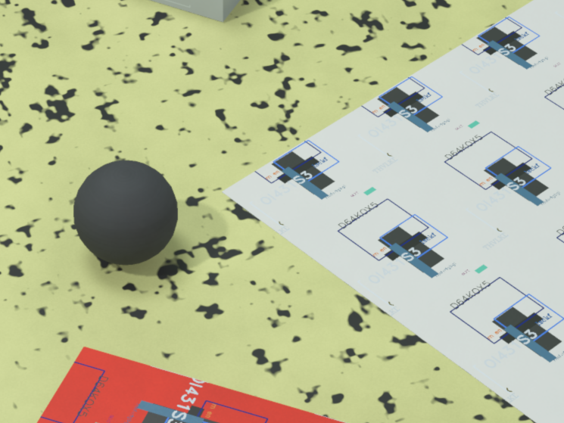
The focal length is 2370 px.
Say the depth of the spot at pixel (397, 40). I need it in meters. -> 1.089
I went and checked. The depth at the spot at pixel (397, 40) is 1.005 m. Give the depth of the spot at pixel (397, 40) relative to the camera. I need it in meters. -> 1.005
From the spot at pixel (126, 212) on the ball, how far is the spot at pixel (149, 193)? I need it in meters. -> 0.012
